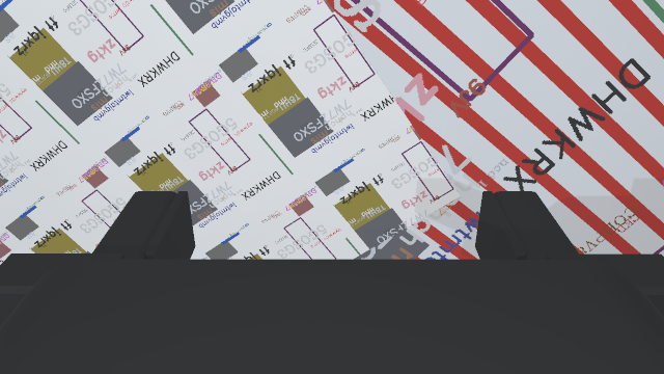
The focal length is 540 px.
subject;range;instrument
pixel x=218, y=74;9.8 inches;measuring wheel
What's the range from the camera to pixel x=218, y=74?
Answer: 9.8 inches.
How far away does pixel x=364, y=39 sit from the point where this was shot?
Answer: Approximately 9.6 inches.
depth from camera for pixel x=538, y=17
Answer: Approximately 9.4 inches.
